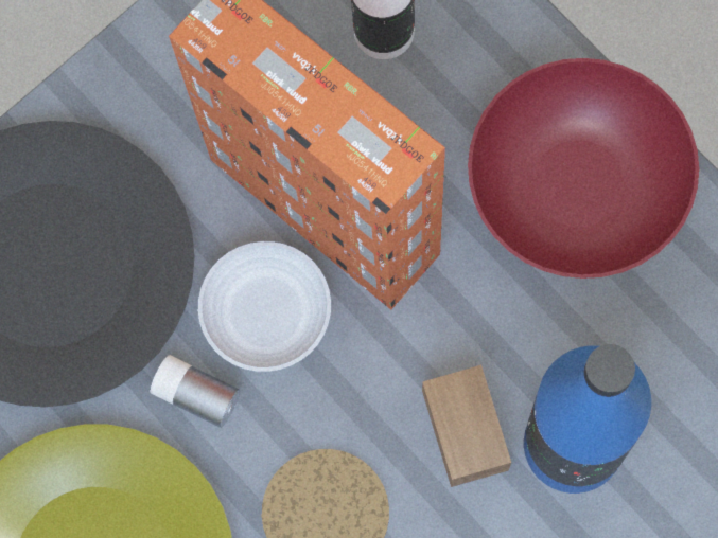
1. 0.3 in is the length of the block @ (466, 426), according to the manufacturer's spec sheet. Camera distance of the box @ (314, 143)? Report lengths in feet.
4.3 feet.
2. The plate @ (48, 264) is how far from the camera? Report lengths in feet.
5.2 feet or so.
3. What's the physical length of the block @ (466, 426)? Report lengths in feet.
0.3 in can't be right. It looks like about 0.3 feet.
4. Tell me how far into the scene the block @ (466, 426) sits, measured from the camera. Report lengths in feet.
Maybe 4.9 feet.
